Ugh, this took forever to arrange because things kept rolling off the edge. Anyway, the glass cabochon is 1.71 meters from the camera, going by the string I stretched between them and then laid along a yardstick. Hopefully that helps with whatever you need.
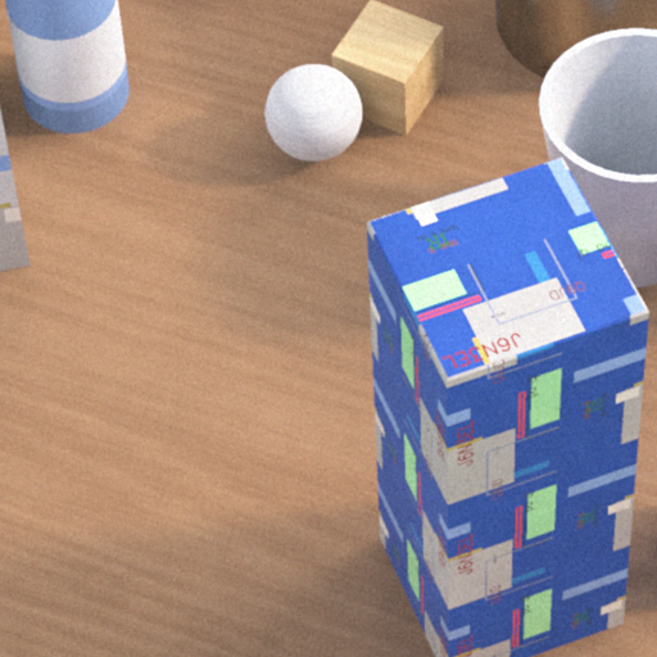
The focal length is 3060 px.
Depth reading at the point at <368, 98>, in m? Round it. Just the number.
1.27
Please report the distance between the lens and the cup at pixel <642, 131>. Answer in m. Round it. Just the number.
1.23
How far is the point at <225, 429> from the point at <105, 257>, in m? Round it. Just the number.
0.1
